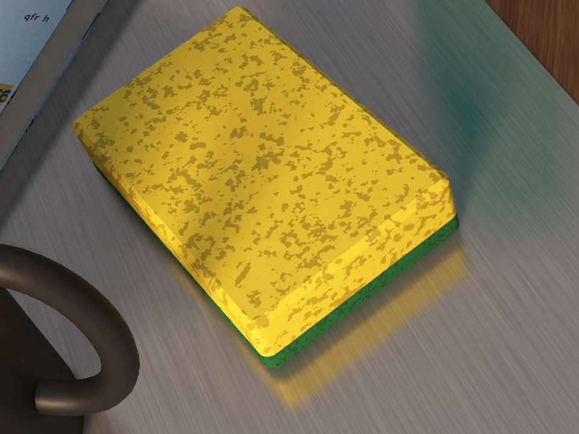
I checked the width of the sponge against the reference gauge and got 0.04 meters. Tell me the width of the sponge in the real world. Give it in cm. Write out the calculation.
Actual size ≈ 4.0 cm, as given
There's nothing to calculate: the width is 4.0 cm.
